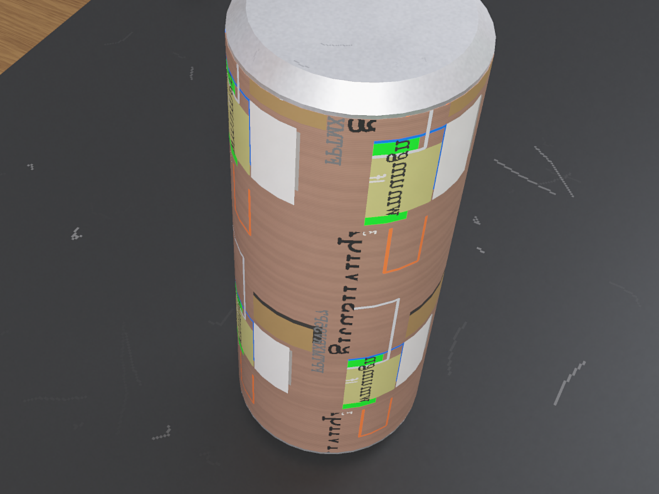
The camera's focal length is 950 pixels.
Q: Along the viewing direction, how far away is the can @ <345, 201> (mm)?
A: approx. 186 millimeters
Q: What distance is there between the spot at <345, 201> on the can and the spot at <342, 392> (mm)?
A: approx. 71 millimeters
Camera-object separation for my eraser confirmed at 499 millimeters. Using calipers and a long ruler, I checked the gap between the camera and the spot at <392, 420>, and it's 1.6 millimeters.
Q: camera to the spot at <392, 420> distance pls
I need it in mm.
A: Roughly 263 millimeters. The 1.6 millimeters figure must have the wrong number or unit.
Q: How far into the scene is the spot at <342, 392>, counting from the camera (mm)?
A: approx. 240 millimeters
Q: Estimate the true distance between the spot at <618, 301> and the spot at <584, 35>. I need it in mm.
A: approx. 142 millimeters
